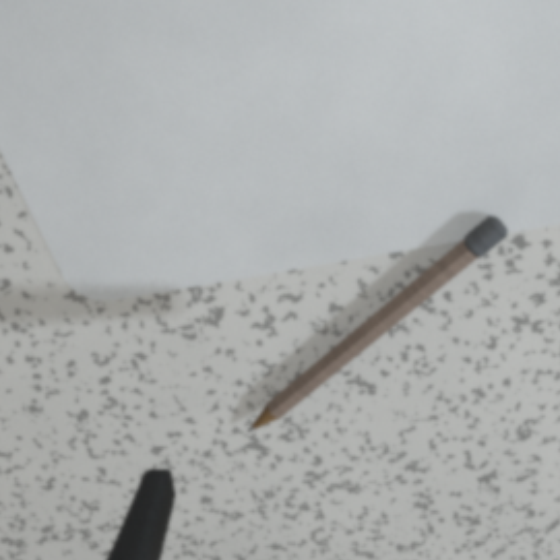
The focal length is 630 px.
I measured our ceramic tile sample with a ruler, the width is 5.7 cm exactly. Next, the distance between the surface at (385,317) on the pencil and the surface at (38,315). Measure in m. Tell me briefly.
Around 0.103 meters, point to point.

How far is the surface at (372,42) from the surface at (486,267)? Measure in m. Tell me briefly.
roughly 0.072 meters

